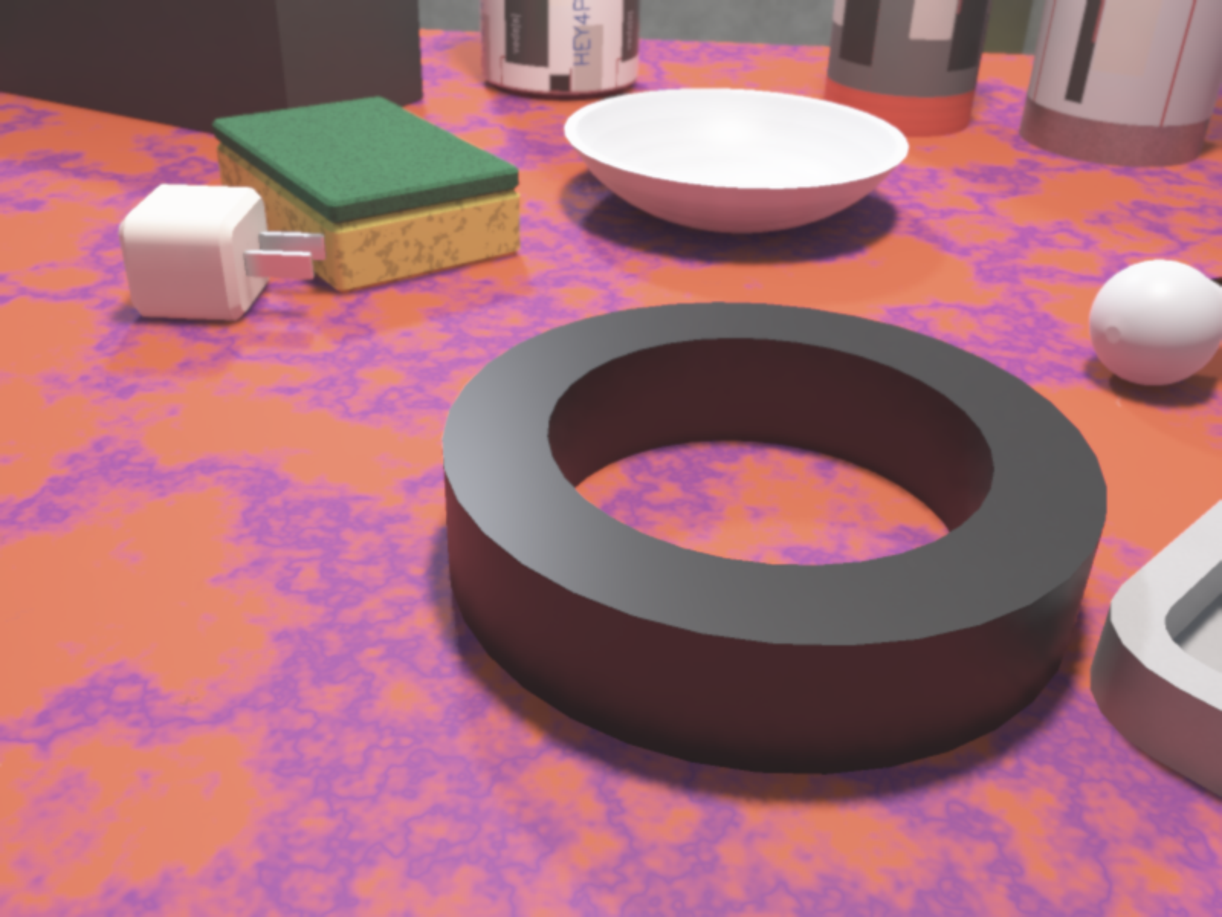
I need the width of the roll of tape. Close to 99 mm.
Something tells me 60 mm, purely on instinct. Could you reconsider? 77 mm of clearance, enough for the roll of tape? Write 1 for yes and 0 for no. 0
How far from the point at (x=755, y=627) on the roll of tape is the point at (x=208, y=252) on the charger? I'd say 180 mm.
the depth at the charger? Roughly 278 mm.
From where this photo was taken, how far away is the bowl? About 399 mm.
